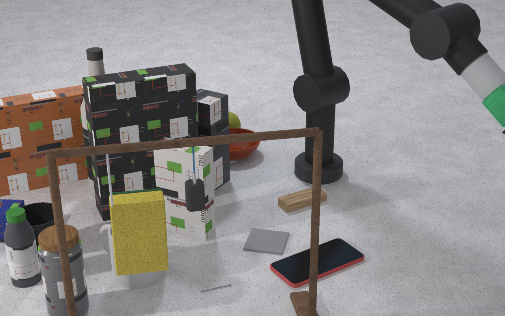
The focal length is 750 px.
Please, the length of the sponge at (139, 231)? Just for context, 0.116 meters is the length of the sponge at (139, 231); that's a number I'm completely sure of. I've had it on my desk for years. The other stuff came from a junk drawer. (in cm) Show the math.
Real size = 11.6 cm, as given
There's nothing to calculate: the length is 11.6 cm.
